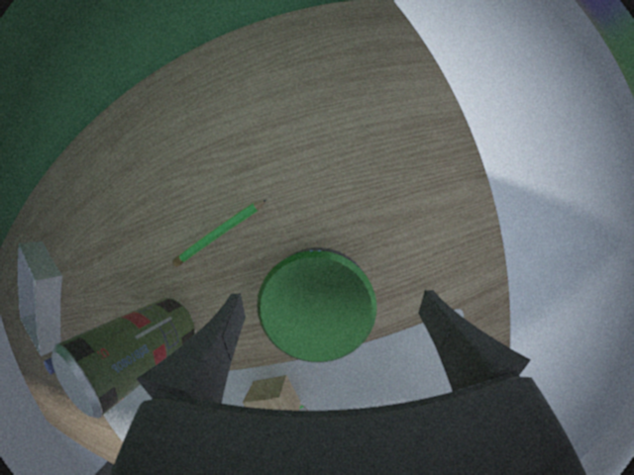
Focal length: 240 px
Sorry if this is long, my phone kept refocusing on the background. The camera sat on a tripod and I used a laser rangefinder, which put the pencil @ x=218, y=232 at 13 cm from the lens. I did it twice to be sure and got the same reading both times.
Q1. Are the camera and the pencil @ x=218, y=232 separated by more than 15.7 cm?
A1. No

